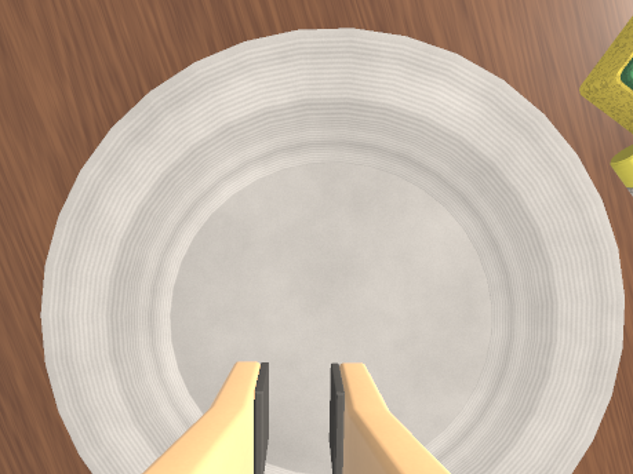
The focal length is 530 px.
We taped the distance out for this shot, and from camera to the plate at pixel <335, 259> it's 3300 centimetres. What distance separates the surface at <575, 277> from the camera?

The depth is 24.6 centimetres.

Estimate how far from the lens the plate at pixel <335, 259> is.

It looks closer to 25.2 centimetres, so I'd double-check that 3300 centimetres.

